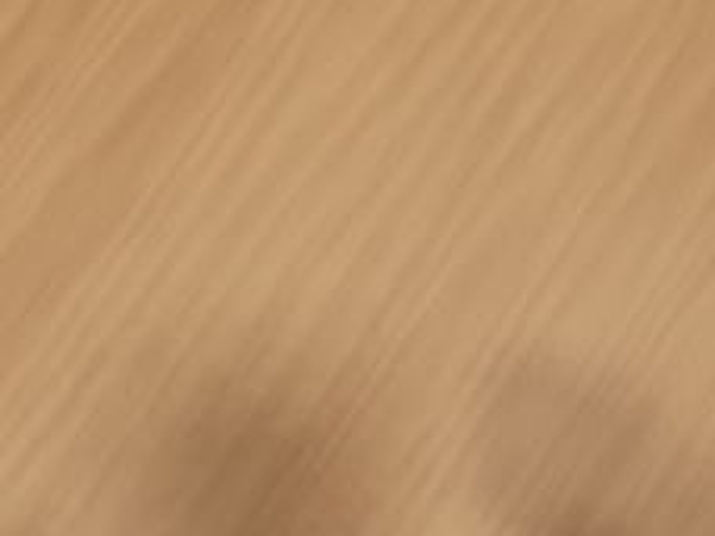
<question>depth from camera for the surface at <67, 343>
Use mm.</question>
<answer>222</answer>
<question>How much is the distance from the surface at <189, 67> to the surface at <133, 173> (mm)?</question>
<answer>23</answer>
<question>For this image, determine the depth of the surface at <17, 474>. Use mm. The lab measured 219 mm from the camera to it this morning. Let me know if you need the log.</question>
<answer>219</answer>
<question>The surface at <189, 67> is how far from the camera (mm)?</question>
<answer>228</answer>
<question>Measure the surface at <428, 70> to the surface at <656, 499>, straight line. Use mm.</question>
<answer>89</answer>
